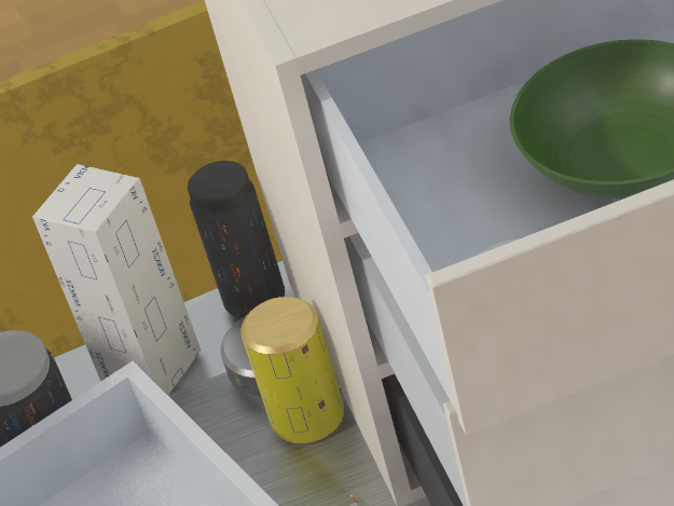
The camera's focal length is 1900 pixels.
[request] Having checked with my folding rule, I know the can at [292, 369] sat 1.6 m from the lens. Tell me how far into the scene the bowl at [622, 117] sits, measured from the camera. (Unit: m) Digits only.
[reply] 1.4
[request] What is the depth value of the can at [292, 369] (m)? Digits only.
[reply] 1.6
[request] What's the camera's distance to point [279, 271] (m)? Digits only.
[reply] 1.8
